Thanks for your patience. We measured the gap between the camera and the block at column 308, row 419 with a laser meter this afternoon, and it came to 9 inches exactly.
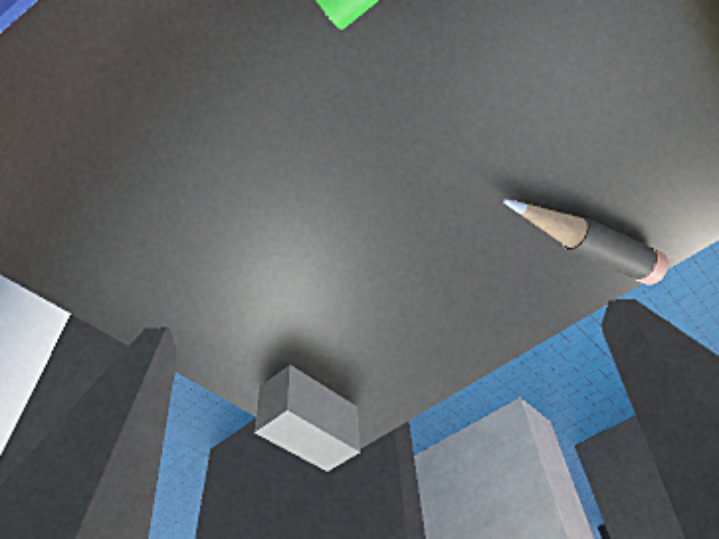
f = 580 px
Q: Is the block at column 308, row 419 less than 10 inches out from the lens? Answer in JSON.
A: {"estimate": true}
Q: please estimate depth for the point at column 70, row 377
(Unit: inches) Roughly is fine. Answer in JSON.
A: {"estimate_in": 17}
